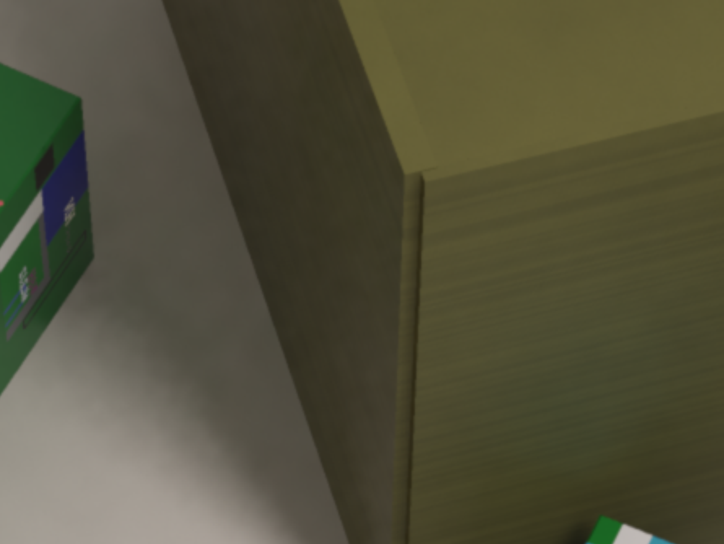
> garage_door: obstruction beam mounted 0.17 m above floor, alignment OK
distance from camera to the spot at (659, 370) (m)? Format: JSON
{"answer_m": 1.155}
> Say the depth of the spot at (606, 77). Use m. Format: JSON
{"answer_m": 1.058}
